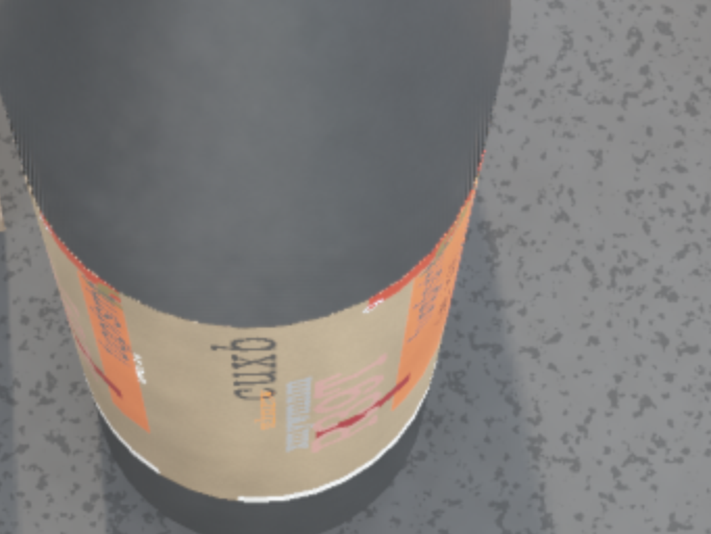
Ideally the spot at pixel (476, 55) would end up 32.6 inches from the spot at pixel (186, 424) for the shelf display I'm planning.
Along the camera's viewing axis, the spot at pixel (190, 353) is 12.8 inches out.
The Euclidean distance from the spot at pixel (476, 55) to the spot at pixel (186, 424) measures 4.6 inches.
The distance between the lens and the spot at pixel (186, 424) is 14.4 inches.
